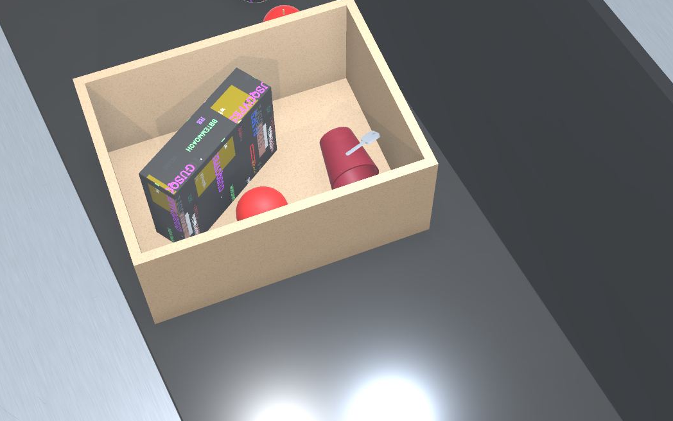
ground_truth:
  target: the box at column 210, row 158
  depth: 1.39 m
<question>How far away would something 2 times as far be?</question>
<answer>2.78 m</answer>
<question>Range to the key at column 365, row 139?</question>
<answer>1.49 m</answer>
